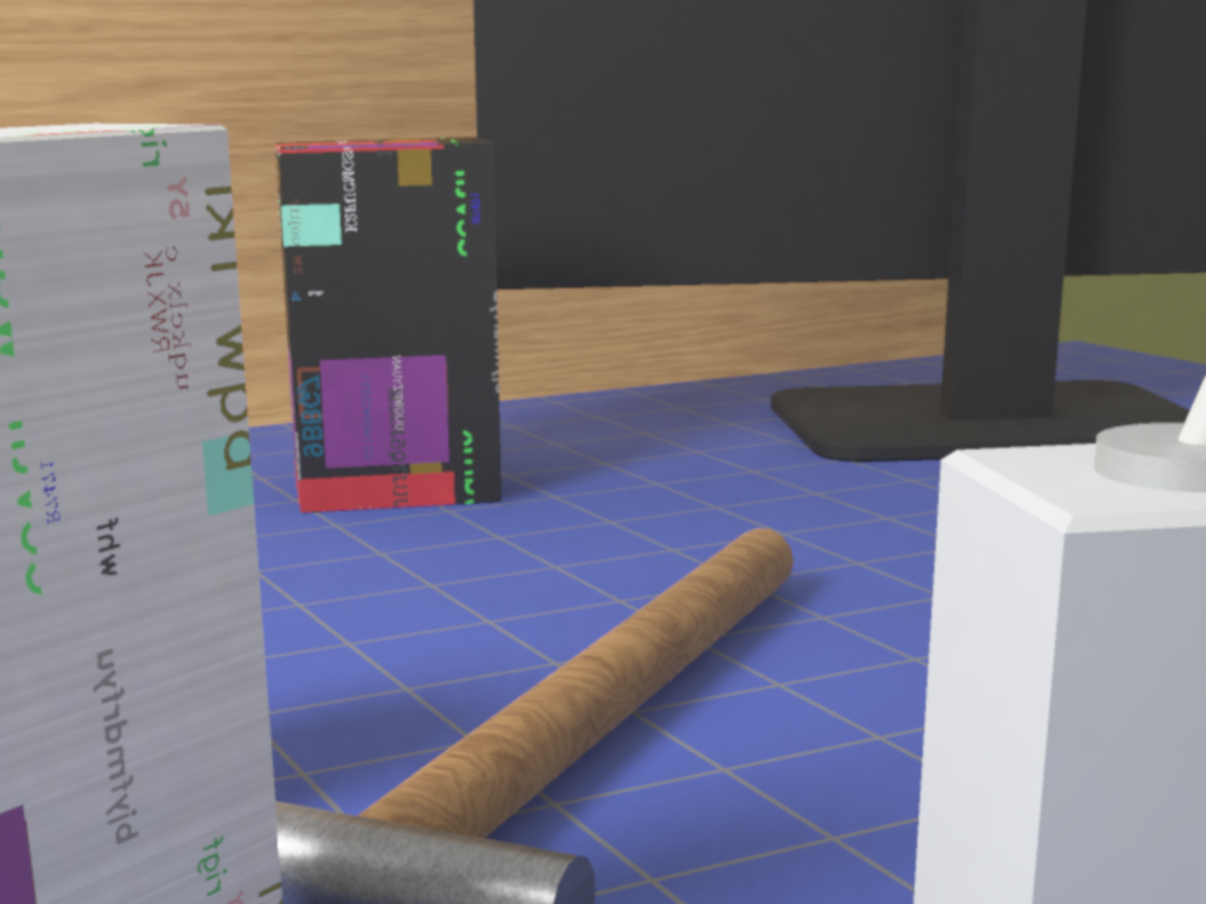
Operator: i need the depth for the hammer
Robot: Approximately 474 millimeters
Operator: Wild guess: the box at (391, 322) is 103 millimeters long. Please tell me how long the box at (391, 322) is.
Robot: Approximately 165 millimeters
